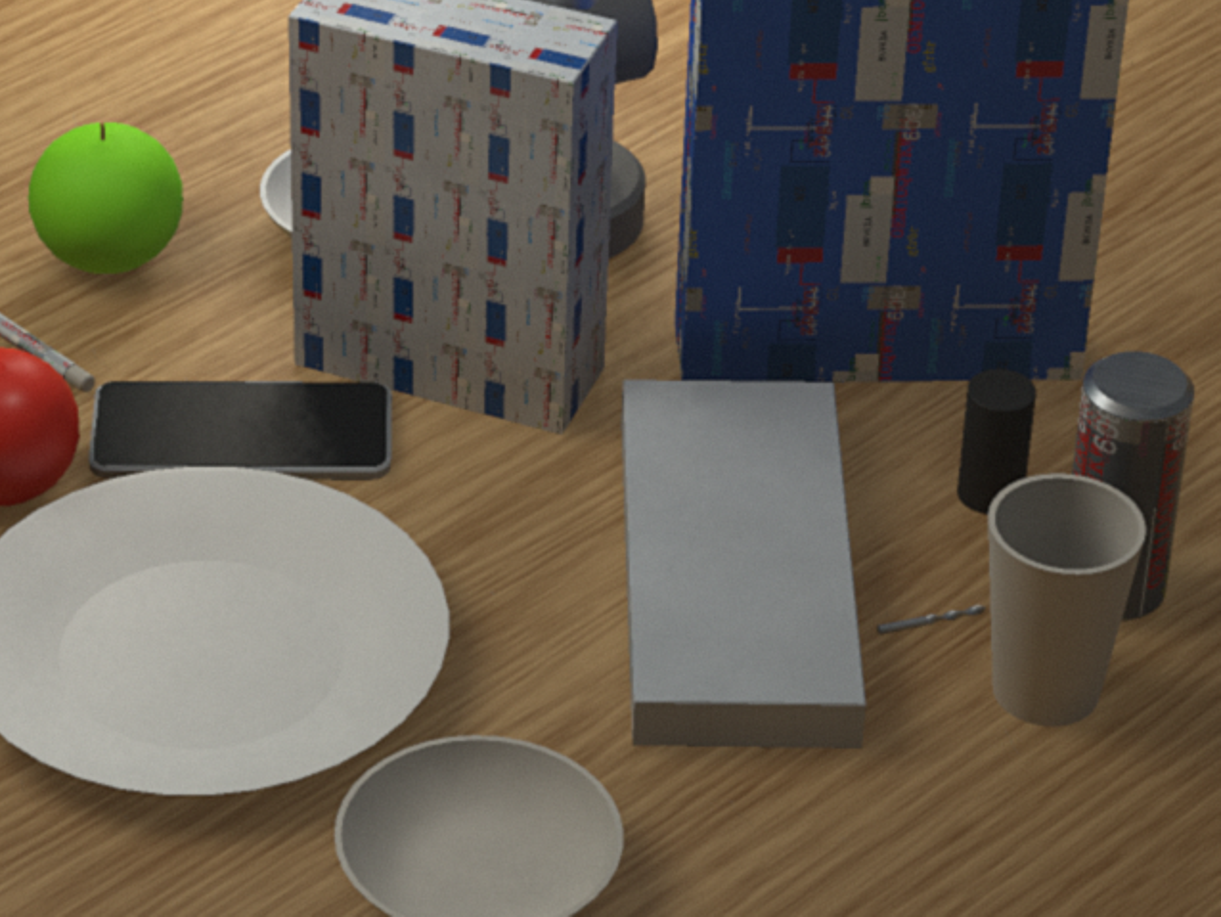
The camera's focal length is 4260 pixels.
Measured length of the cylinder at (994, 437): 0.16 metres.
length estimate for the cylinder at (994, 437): 0.16 metres
